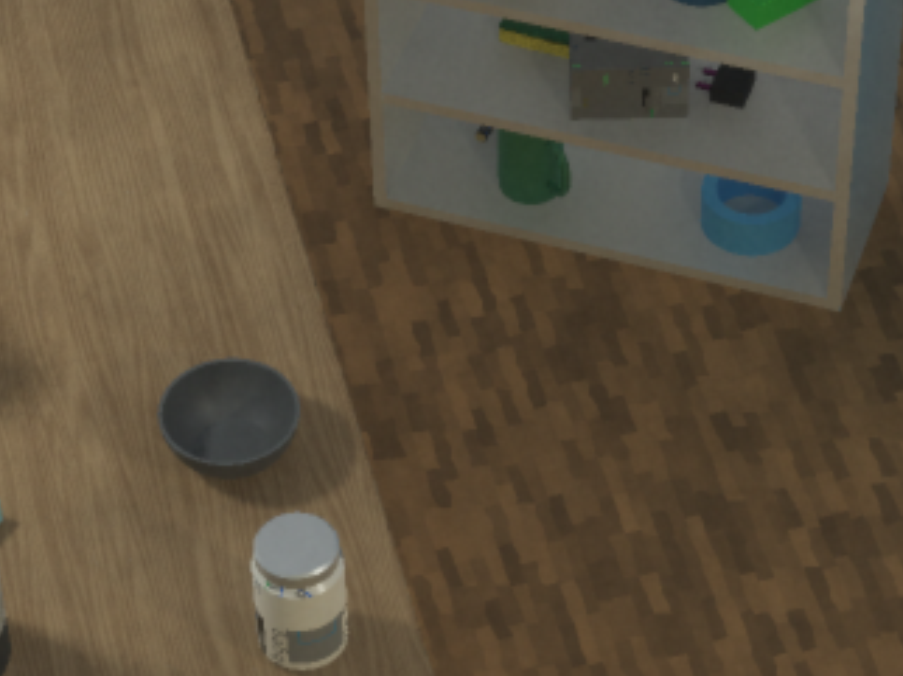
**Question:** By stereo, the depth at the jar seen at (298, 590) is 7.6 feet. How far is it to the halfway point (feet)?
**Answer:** 3.8 feet

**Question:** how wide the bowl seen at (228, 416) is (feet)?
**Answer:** 0.3 feet

